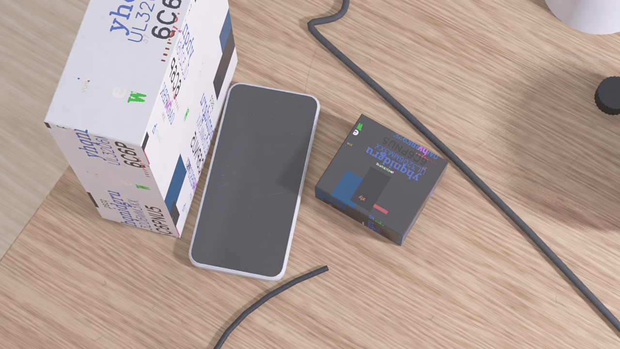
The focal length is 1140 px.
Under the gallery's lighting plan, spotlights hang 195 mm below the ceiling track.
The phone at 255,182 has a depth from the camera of 877 mm.
